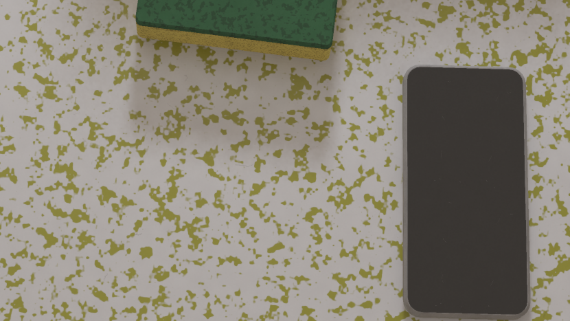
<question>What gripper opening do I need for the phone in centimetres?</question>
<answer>7.1 centimeters.</answer>
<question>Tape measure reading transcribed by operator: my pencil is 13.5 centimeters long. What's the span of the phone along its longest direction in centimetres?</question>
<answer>14.7 centimeters.</answer>
